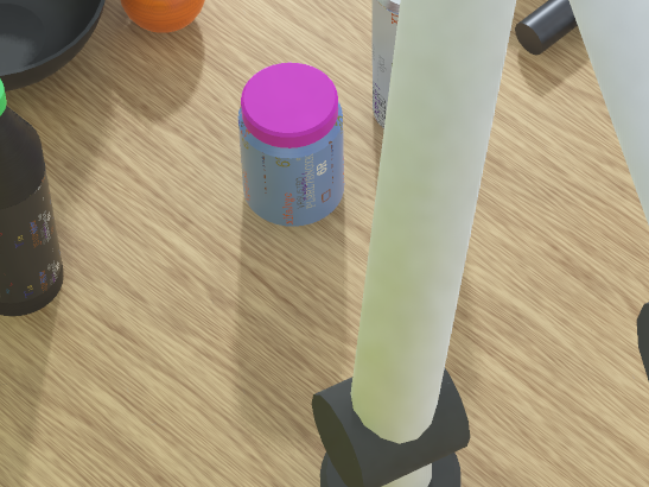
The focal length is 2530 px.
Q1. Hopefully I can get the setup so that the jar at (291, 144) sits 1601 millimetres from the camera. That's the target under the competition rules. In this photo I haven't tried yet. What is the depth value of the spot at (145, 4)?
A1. 1767 millimetres.

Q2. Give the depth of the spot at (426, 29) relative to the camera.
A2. 1104 millimetres.

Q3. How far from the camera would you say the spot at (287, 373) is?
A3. 1630 millimetres.

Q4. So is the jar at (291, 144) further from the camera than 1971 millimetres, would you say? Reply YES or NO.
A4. NO.

